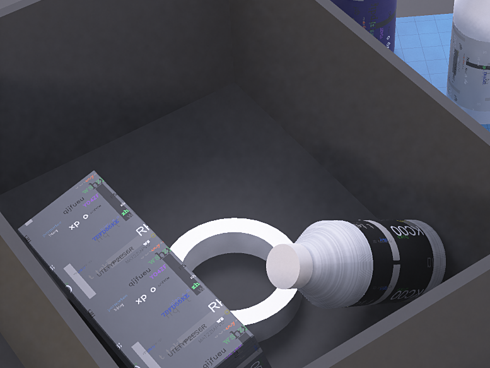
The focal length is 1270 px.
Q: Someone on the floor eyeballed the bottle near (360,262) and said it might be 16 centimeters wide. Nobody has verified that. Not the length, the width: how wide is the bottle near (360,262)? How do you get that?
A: Depth ≈ 87.3 cm
Endpoints: (355, 220), (356, 306)
Apparent span = √((356 − 355)² + (306 − 220)²) = 86 px
Physical span = depth × apparent span ÷ focal length = 87.3 × 86 ÷ 1270 = 5.9 cm
